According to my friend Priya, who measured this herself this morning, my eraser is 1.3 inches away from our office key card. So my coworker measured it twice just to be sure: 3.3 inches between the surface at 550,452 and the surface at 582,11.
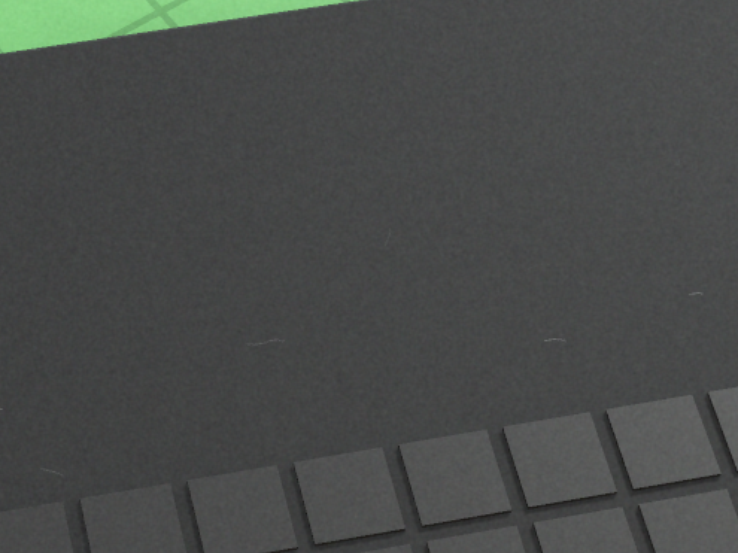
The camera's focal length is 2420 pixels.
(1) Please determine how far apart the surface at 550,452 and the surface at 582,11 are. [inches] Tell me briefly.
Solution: 3.3 inches, as you mentioned.
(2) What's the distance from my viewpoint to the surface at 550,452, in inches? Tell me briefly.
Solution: 14.2 inches.
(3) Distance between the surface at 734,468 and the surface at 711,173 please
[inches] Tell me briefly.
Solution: I get 2.1 inches.
